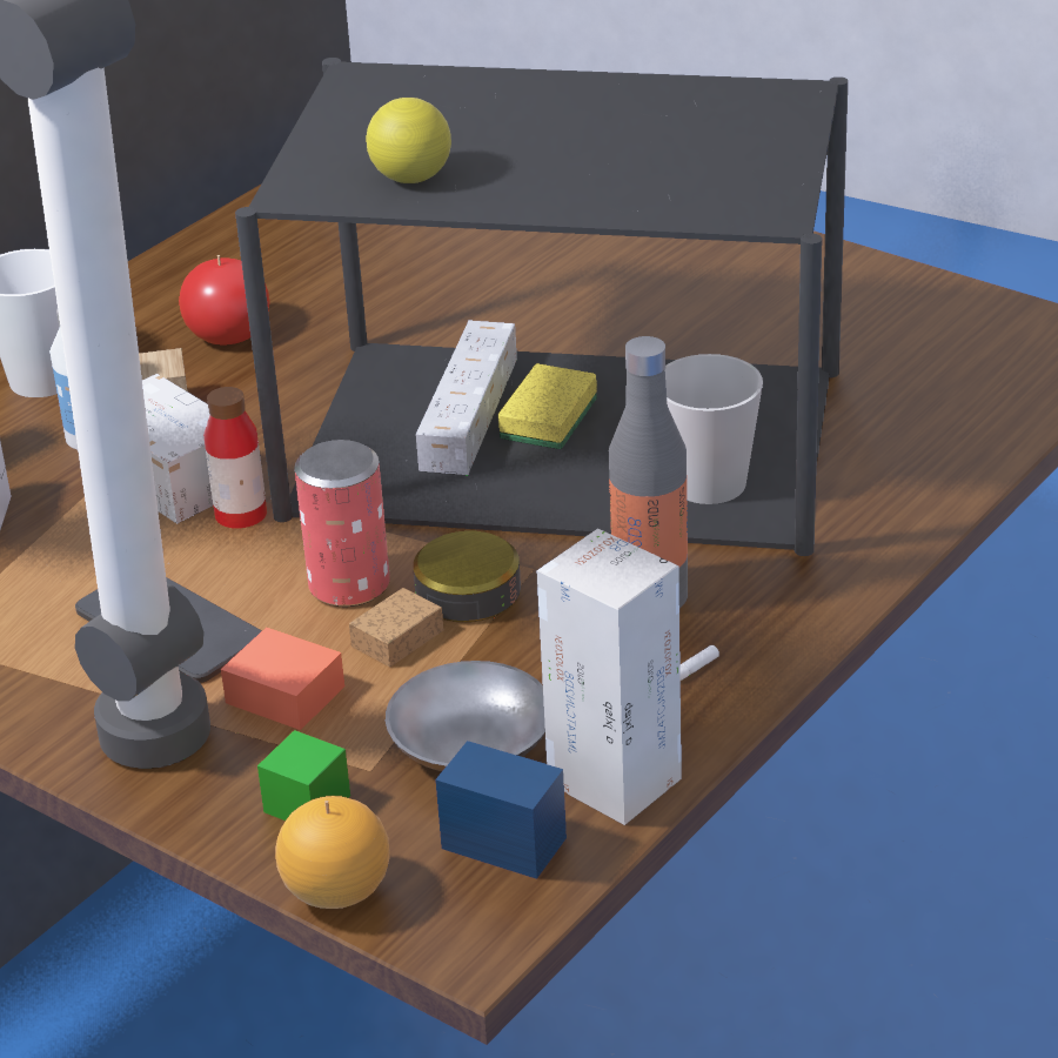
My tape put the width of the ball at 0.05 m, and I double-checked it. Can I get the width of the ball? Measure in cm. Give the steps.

Physical size = 5.0 cm (as stated)
There's nothing to calculate: the width is 5.0 cm.
